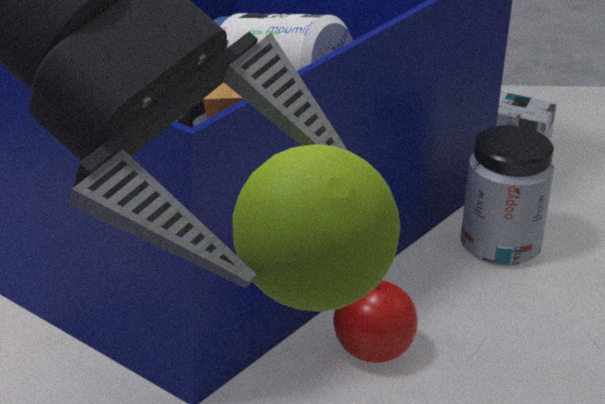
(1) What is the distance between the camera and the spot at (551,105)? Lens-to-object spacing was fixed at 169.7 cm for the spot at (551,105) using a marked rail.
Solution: 169.7 cm
